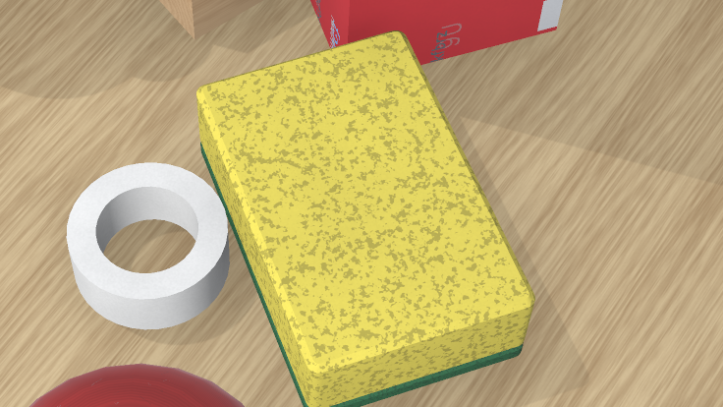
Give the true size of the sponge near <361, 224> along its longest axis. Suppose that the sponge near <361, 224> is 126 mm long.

126 mm.

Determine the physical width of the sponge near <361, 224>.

85 mm.

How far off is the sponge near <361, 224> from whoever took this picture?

539 mm.

